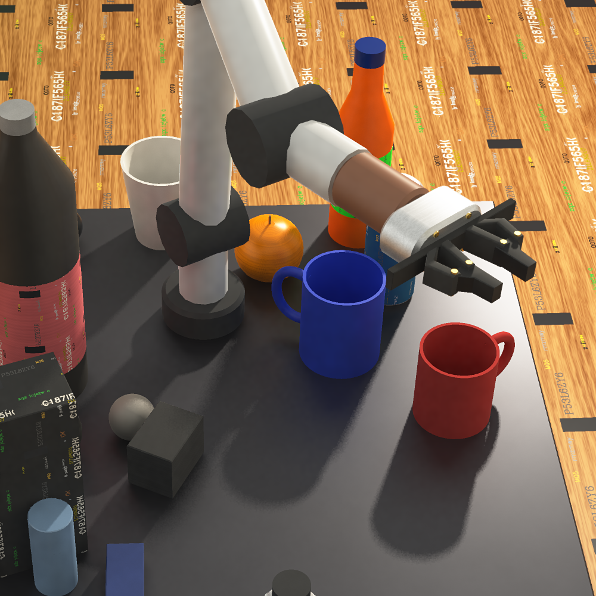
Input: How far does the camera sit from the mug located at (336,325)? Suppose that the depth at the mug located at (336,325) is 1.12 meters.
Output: 1.12 meters
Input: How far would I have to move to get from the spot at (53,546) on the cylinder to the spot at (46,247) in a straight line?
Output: 0.18 meters
